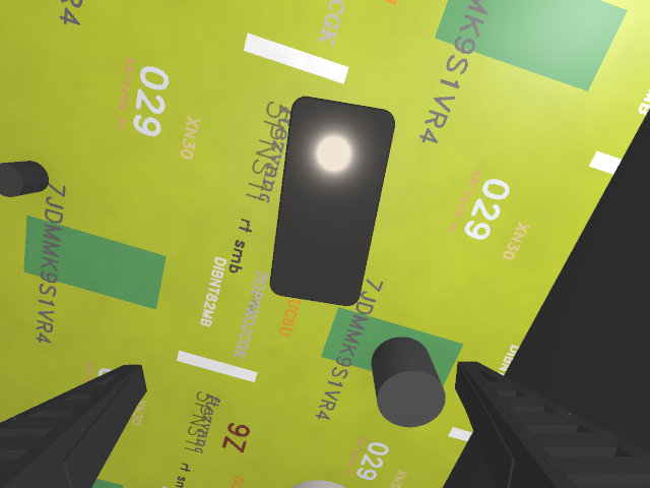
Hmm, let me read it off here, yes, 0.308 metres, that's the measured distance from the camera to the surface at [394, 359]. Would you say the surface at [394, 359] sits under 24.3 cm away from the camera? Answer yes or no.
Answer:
No
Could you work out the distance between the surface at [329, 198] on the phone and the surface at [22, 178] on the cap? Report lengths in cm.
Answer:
It comes to 24.1 cm.
